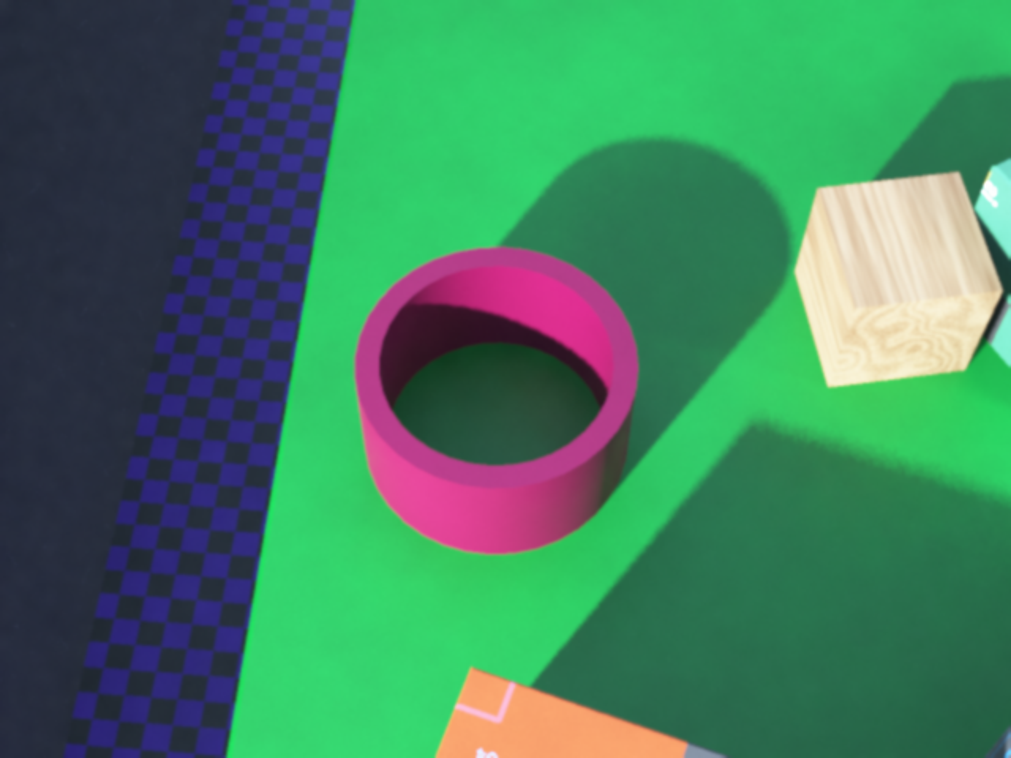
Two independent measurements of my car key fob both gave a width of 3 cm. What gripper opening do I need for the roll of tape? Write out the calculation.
Depth ≈ 51.4 cm
Opposite edges: (359, 401), (632, 401)
Size in the image = 632 - 359 = 273 px
Focal length ≈ 1610 px
Actual size = depth × size in the image / focal length = 51.4 × 273 / 1610 = 8.7 cm
